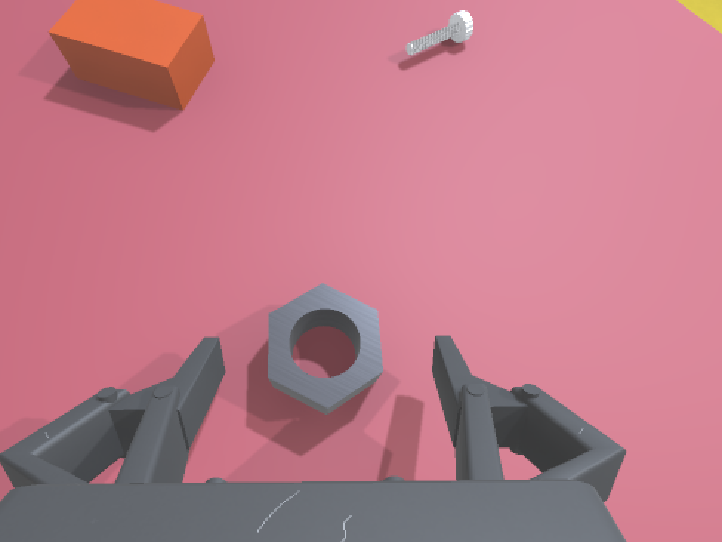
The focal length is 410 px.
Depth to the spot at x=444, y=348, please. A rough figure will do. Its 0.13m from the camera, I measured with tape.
0.13m.

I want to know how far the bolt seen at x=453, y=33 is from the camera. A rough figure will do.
0.23m.

